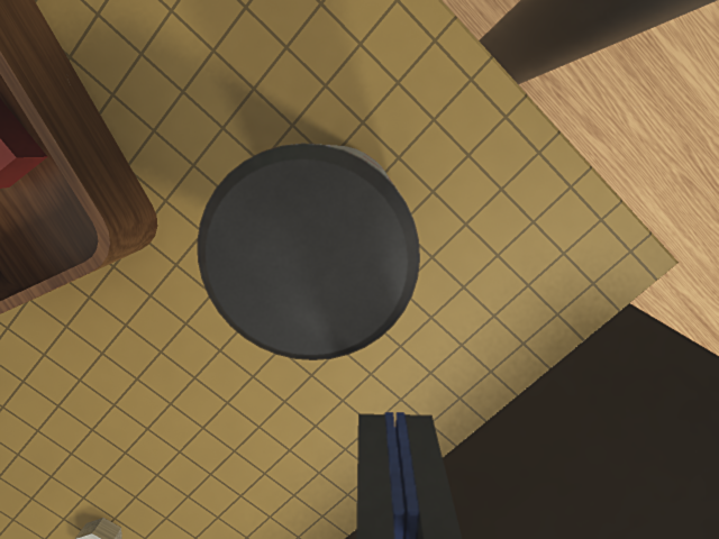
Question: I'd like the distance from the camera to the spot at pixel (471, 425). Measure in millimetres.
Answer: 275 mm.

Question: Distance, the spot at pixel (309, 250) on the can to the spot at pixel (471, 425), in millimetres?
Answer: 210 mm.

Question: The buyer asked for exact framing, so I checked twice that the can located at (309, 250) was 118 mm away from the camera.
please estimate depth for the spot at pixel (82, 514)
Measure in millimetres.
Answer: 302 mm.

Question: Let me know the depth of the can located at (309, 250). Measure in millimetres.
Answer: 118 mm.

